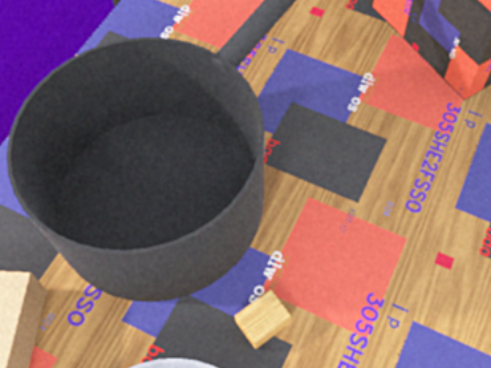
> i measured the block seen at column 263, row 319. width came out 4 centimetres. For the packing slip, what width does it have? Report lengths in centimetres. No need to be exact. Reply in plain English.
4 centimetres, as you mentioned.
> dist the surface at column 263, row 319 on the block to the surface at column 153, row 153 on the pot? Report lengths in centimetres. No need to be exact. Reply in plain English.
Straight line: 22 centimetres.
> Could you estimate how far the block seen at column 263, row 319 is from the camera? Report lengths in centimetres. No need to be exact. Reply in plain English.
That's 59 centimetres.
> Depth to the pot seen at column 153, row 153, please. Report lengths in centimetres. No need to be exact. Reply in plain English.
70 centimetres.
